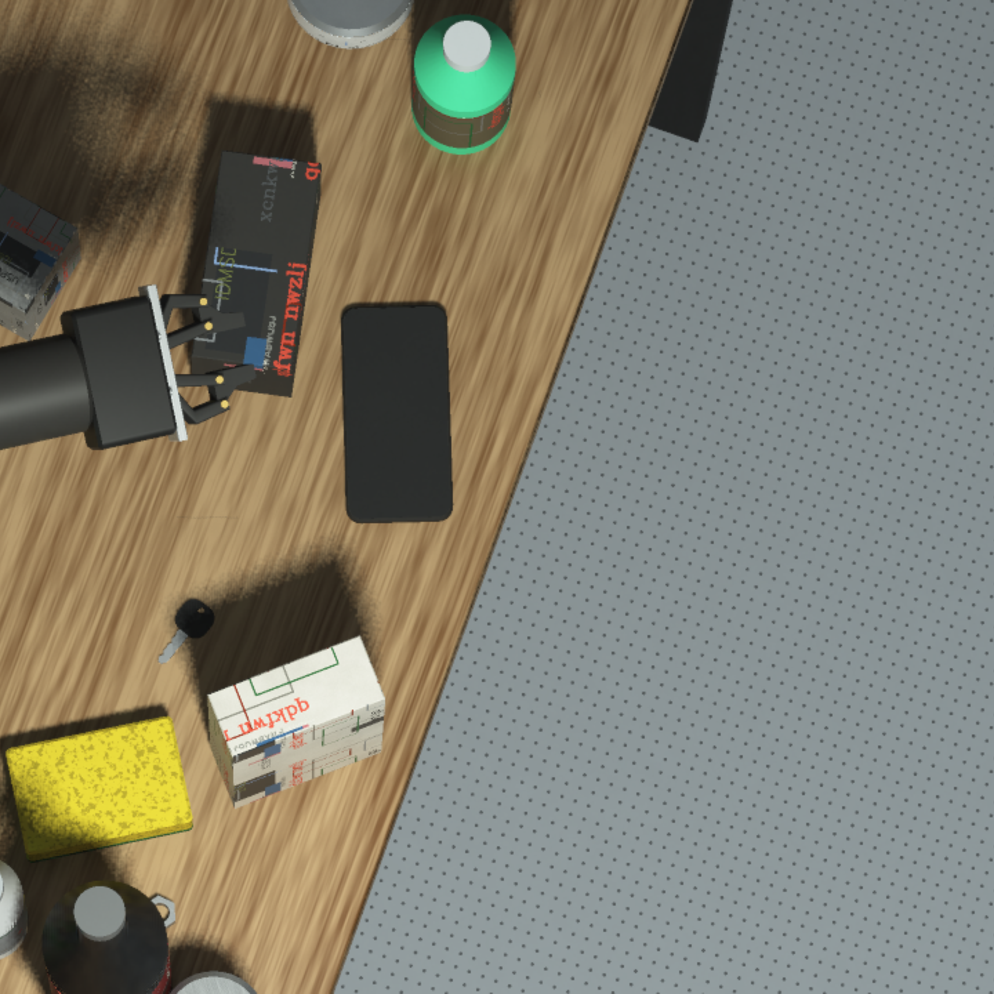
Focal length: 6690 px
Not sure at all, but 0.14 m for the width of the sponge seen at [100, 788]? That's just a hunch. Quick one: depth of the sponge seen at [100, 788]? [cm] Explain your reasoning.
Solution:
Actual span: about 7.4 cm
Edge pixels: (88, 732), (111, 845)
Apparent span = sqrt((111 - 88)^2 + (845 - 732)^2) = 115 px
Distance from the camera = focal length * actual span / apparent span = 6690 * 7.4 / 115 = 430.5 cm
